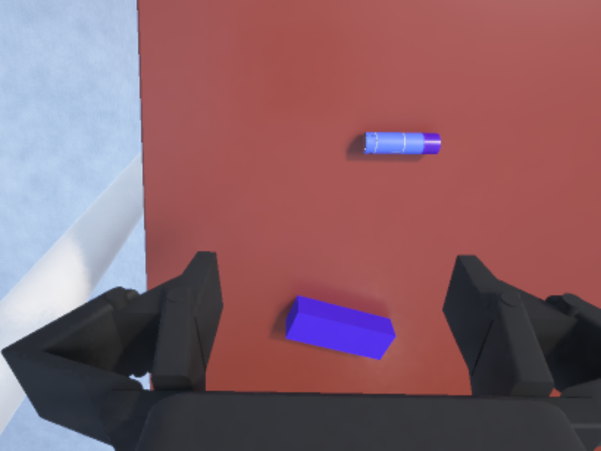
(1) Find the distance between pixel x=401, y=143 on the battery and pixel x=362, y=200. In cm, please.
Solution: 5.6 centimeters
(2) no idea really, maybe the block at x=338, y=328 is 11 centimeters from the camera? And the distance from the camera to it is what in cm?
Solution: 32.3 centimeters
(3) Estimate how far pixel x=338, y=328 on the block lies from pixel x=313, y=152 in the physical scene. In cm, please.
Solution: 15.4 centimeters
